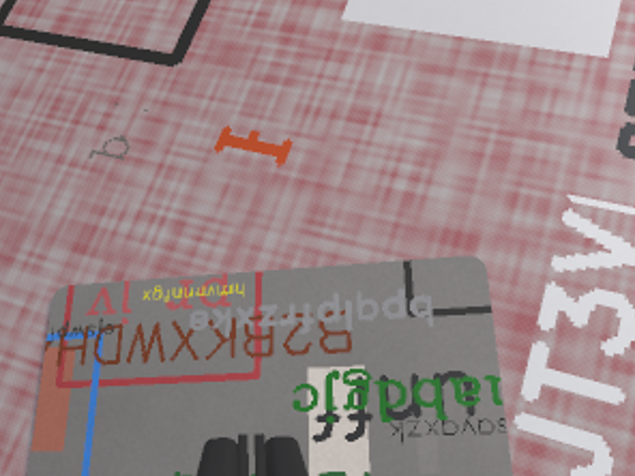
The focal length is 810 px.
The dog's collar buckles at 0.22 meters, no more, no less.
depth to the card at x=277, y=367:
0.15 meters
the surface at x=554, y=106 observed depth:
0.16 meters
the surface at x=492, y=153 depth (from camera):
0.16 meters
